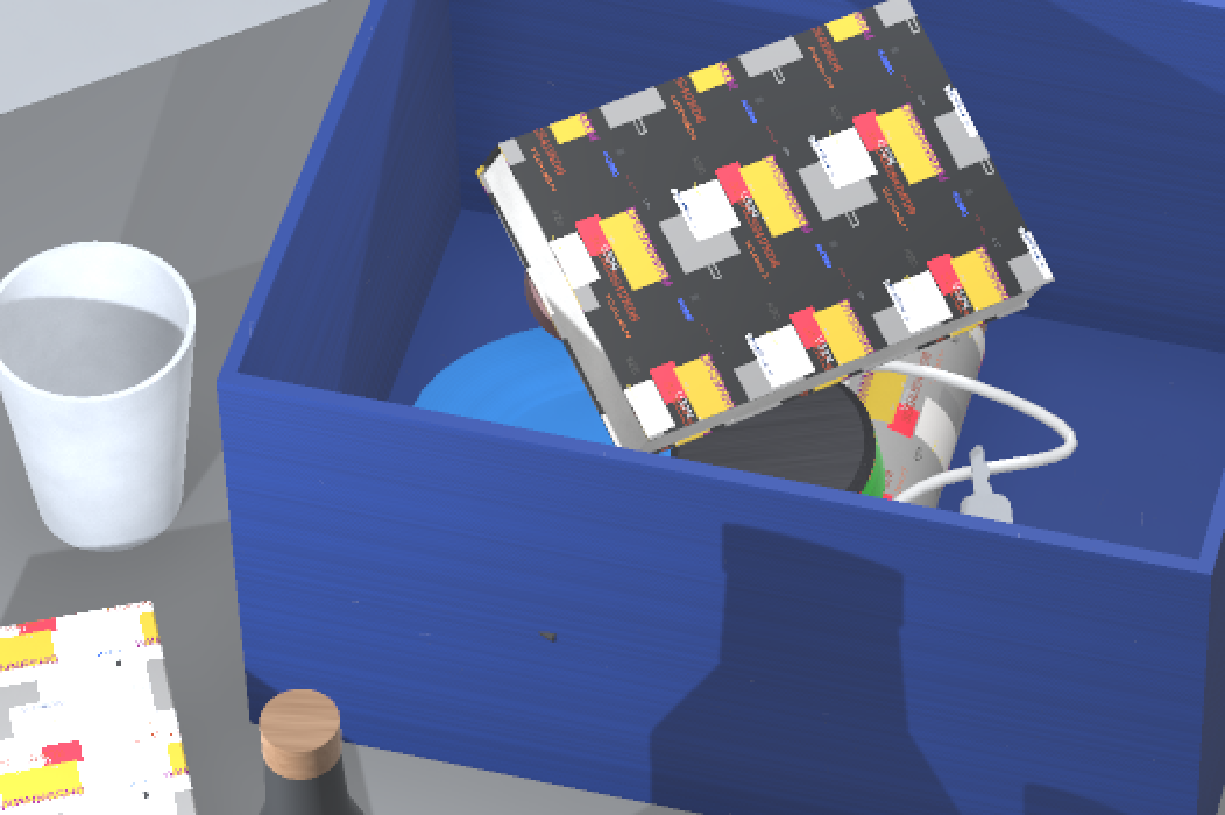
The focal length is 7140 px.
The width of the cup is 8 centimetres.
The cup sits 304 centimetres from the camera.
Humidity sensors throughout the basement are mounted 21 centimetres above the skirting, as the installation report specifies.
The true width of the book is 14 centimetres.
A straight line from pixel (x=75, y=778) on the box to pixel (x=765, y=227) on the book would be 35 centimetres long.
